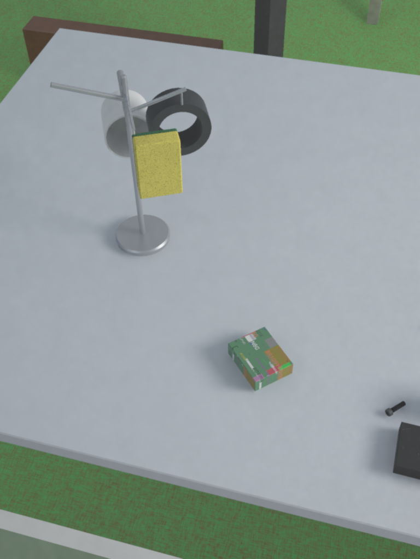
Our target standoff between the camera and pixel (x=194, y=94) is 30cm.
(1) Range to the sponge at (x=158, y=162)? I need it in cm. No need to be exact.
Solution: Approx. 108cm
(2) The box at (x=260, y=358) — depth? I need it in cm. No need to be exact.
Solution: Approx. 117cm
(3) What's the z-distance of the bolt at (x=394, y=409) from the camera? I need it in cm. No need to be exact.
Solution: Approx. 112cm
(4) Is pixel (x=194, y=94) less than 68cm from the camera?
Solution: No
